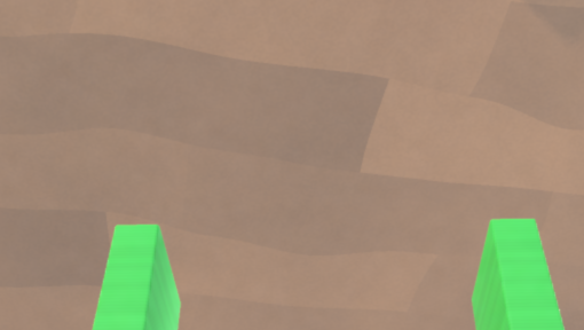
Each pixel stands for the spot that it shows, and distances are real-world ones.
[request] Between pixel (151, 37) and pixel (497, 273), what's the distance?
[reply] Approx. 9.3 centimeters.
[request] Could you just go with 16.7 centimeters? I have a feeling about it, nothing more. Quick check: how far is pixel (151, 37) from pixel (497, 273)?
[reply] Approx. 9.3 centimeters.
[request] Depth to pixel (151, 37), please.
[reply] Approx. 17.9 centimeters.
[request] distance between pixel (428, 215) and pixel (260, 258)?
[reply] Approx. 4.5 centimeters.
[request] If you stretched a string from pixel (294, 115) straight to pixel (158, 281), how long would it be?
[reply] Approx. 7.8 centimeters.
